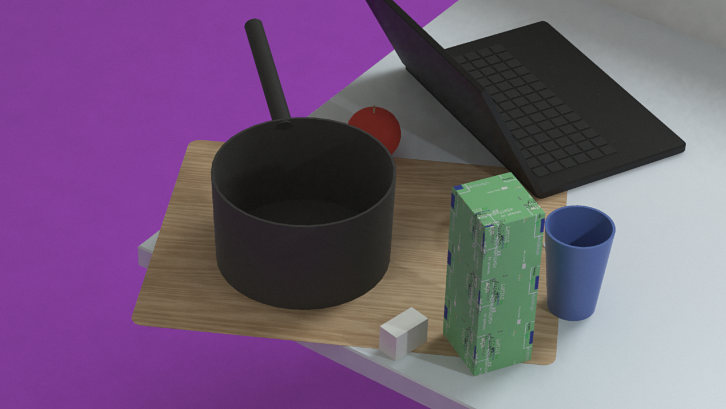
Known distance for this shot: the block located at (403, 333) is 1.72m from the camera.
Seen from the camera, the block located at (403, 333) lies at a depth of 1.72m.
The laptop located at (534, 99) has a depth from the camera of 2.04m.
